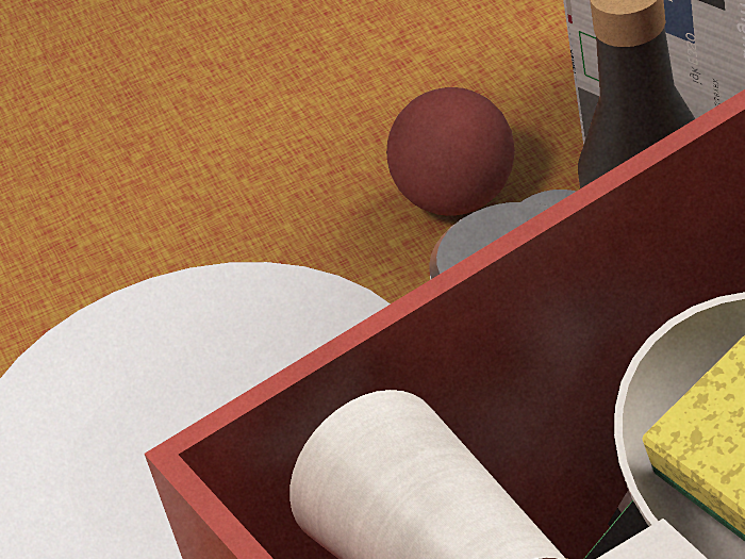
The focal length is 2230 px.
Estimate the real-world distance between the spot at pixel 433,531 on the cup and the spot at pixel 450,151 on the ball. 42.9 centimetres.
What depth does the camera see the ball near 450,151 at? 115.4 centimetres.
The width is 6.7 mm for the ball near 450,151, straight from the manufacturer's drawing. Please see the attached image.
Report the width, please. That 6.7 mm doesn't fit this picture. I'd estimate 6.7 centimetres.
